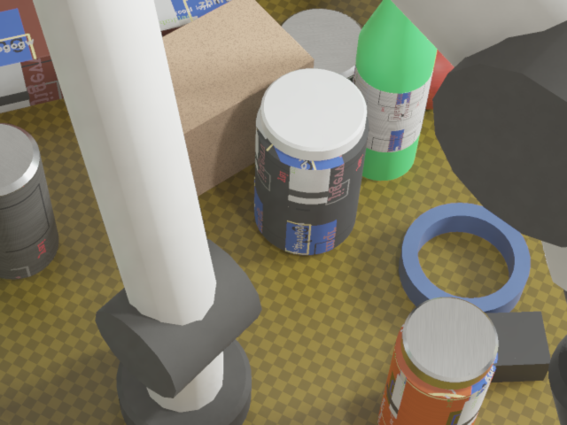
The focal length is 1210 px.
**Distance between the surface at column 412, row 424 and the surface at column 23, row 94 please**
Estimated: 44.6 cm.

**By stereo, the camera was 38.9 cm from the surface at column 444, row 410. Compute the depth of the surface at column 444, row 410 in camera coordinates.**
The stated value is 38.9 cm.

